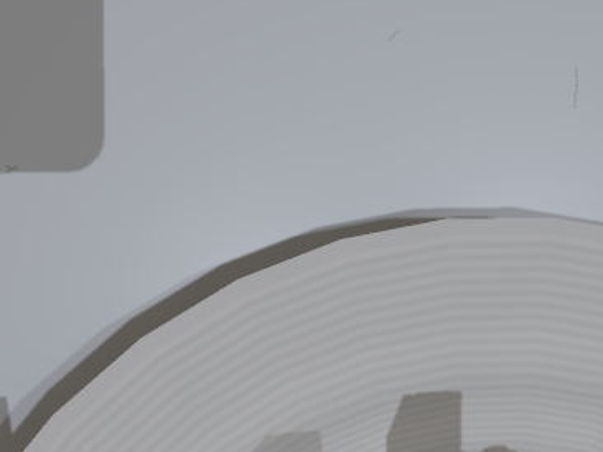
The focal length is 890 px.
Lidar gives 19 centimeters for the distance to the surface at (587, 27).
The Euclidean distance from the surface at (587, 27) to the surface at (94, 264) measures 11.4 centimeters.
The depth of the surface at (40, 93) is 17.3 centimeters.
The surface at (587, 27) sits 19 centimeters from the camera.
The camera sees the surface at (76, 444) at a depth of 15.7 centimeters.
